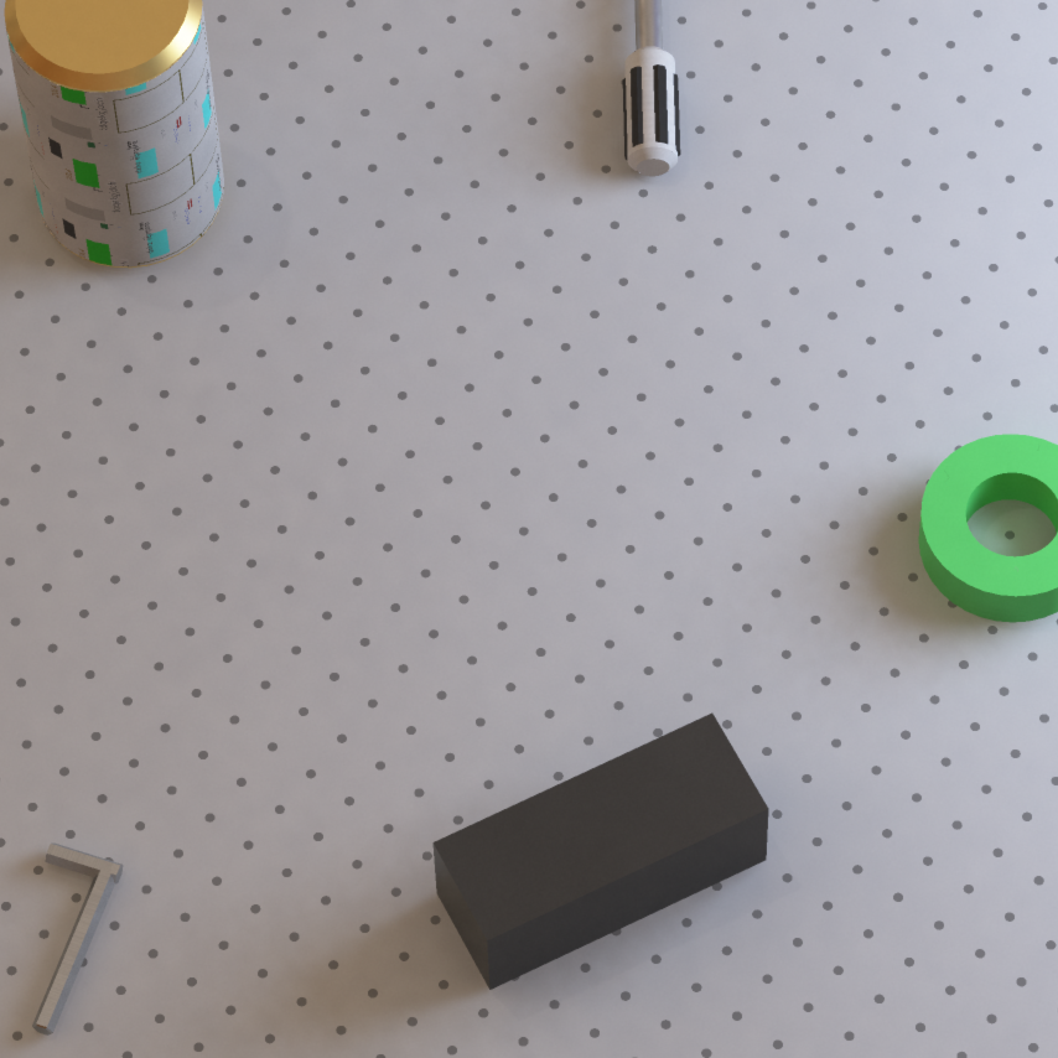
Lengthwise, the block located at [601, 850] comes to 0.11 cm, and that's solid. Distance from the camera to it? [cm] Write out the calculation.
0.11 cm can't be right, so I'll go by the picture.
Physical size ≈ 10.7 cm
Opposite edges: (452, 920), (751, 779)
Size in the image = √((751 − 452)² + (920 − 779)²) = 331 px
Focal length ≈ 5610 px
Distance = focal length × physical size / size in the image = 5610 × 10.7 / 331 = 181.4 cm
